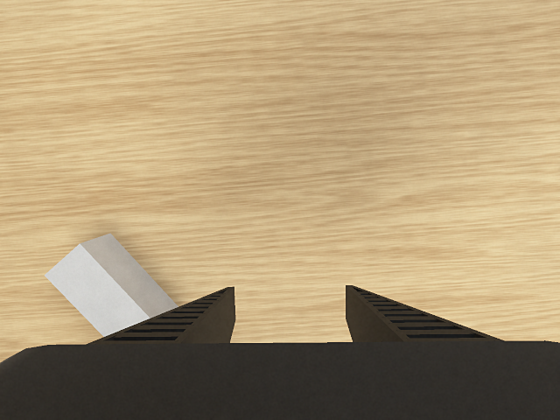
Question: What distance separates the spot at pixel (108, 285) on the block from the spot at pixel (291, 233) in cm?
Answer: 12

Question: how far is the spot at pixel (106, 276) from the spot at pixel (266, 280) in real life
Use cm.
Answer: 10.2

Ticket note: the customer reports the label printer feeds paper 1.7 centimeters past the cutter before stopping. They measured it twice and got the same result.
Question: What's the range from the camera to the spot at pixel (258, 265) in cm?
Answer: 19.9

